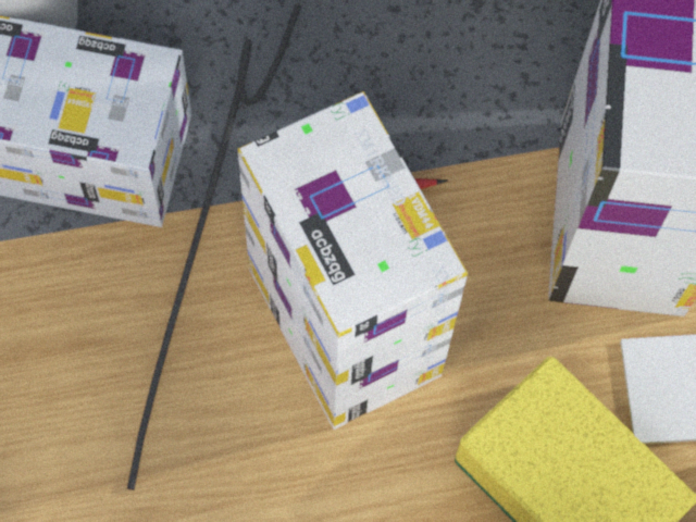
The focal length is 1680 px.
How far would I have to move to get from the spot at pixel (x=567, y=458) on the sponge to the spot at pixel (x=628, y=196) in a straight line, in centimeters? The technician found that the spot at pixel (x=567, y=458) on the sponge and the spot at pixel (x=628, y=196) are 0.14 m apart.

14 centimetres.

